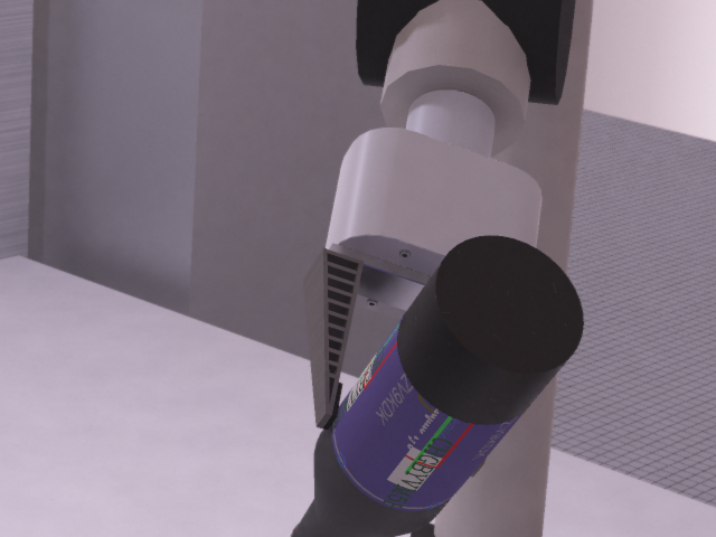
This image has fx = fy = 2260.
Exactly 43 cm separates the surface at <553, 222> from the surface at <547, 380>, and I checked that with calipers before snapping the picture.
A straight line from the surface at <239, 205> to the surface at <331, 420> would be 126.8 cm long.
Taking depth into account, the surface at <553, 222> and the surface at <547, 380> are 43 cm apart.
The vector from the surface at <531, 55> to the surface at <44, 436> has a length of 87.1 cm.
